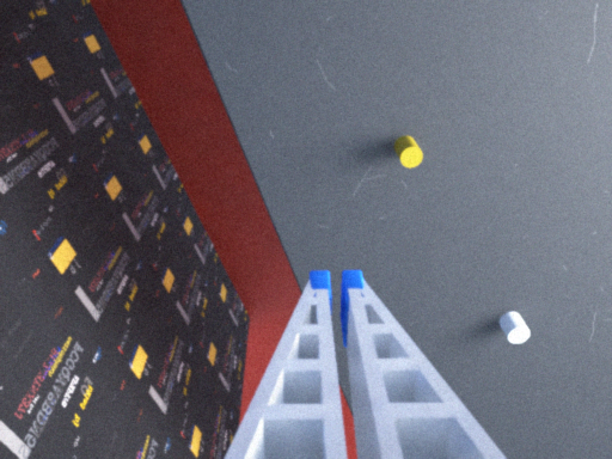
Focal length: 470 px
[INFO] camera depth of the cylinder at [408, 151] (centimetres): 37.5
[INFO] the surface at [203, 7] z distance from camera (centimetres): 34.1
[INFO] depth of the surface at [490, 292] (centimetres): 48.8
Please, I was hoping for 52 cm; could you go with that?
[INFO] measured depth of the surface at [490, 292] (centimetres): 48.8
